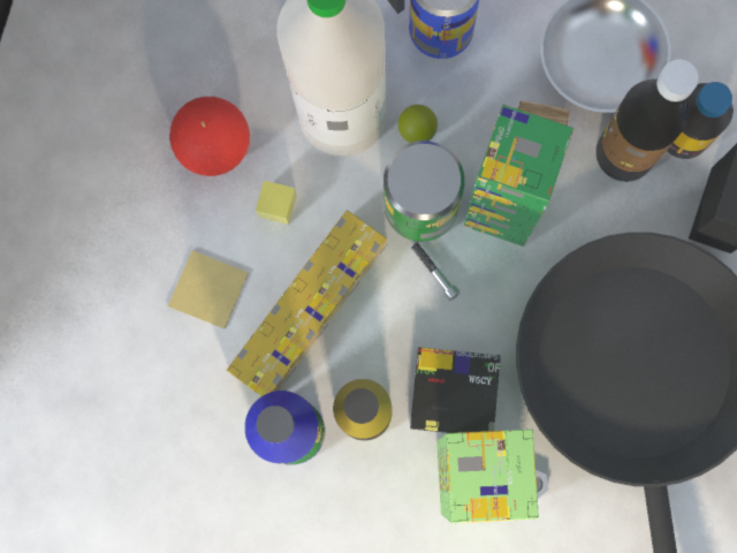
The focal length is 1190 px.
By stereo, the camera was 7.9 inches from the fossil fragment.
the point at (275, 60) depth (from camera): 47.7 inches
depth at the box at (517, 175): 38.8 inches
